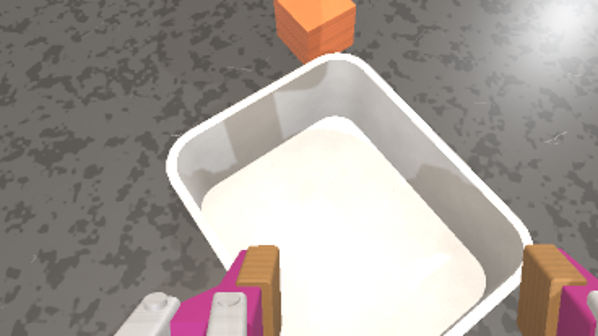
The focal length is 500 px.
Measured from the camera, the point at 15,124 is 0.319 m away.
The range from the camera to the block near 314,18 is 0.301 m.
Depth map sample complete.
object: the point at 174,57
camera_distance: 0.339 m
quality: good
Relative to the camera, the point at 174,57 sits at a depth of 0.339 m.
